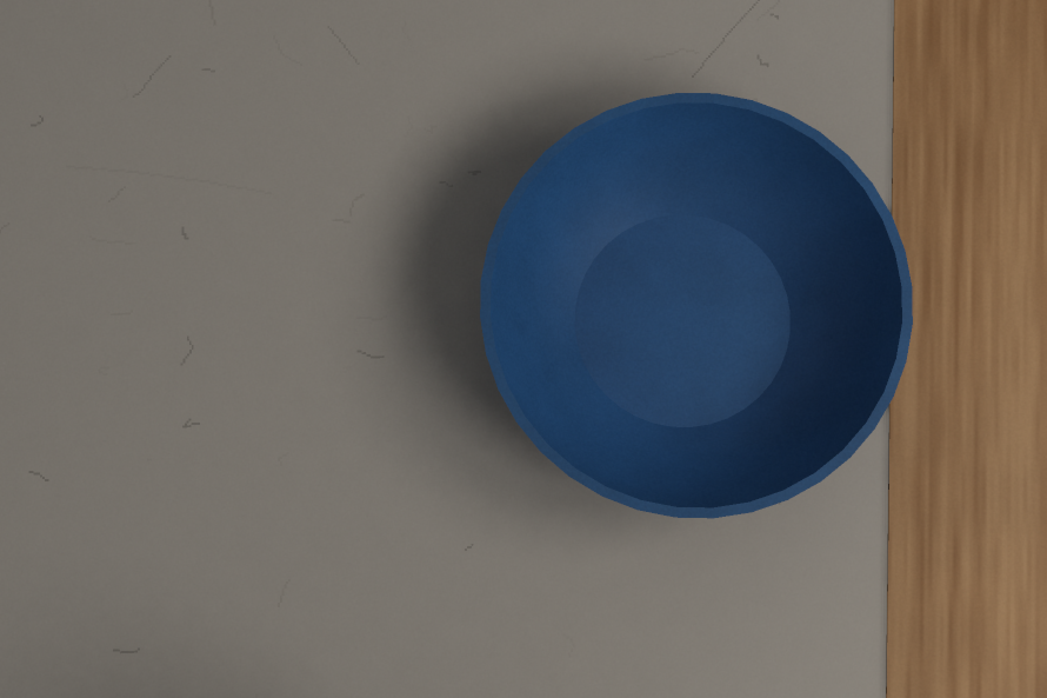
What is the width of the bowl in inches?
Approx. 4.9 inches.
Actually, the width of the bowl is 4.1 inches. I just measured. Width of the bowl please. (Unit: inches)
4.1 inches.
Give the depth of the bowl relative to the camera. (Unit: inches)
Approx. 15.2 inches.
